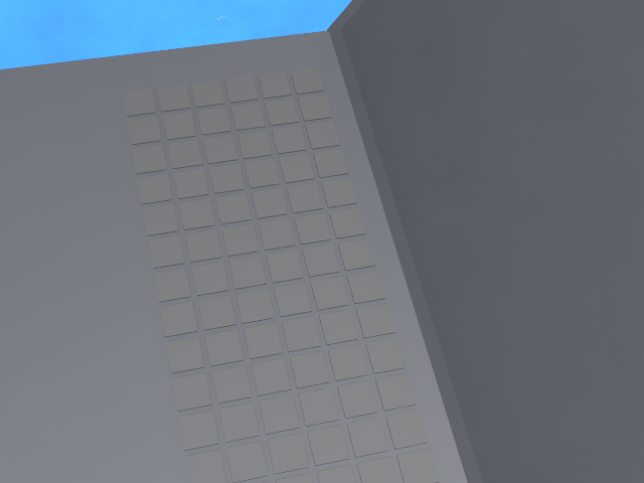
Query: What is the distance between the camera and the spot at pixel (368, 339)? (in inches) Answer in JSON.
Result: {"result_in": 18.7}
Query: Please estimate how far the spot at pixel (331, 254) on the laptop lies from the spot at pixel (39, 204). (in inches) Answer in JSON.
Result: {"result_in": 6}
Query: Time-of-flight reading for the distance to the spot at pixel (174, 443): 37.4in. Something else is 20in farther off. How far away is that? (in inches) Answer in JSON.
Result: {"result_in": 57.4}
